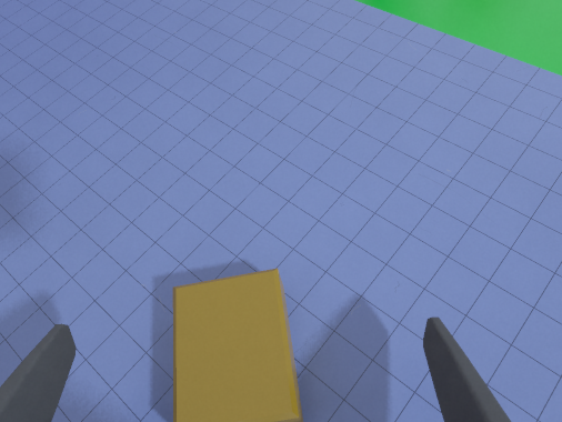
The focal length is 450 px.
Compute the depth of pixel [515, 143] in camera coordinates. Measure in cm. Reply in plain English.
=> Approximately 17.2 cm.
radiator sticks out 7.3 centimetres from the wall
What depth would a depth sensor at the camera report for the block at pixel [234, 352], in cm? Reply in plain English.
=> The block at pixel [234, 352] sits about 12.6 cm away.
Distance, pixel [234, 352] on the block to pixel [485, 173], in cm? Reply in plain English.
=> About 11 cm.
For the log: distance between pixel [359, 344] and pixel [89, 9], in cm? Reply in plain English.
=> roughly 23.7 cm
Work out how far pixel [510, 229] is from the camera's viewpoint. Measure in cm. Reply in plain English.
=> Looks like 15.4 cm.
